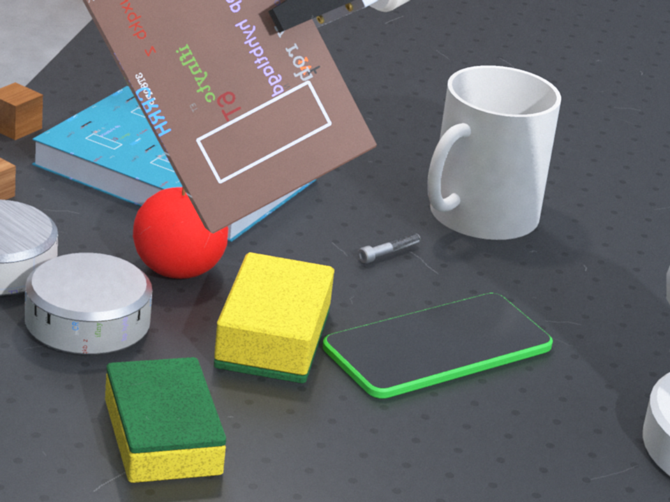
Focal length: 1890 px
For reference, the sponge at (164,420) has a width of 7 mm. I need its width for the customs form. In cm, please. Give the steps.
7 mm can't be right, so I'll go by the picture.
Depth ≈ 118.6 cm
Edge pixels: (112, 423), (217, 414)
Apparent size = √((217 - 112)² + (423 - 414)²) = 105 px
True size = depth · apparent size / focal length = 118.6 · 105 / 1890 = 6.6 cm
